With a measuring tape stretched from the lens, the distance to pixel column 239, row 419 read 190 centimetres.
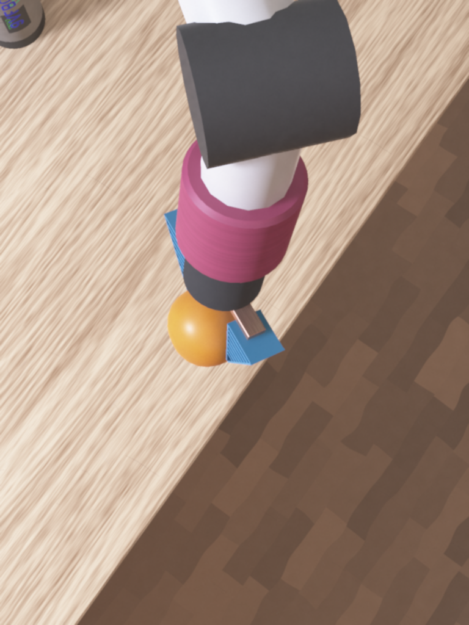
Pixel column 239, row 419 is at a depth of 190 centimetres.
